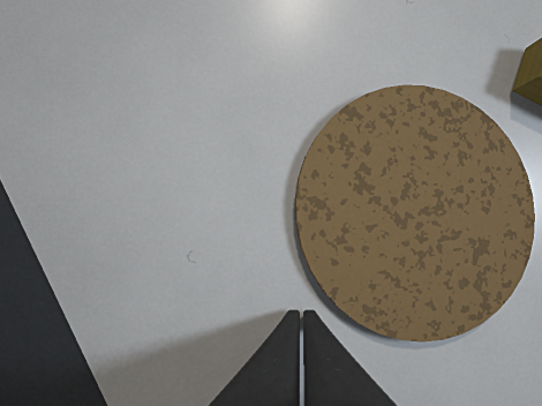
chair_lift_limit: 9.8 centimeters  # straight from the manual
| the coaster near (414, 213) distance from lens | 11.9 centimeters |
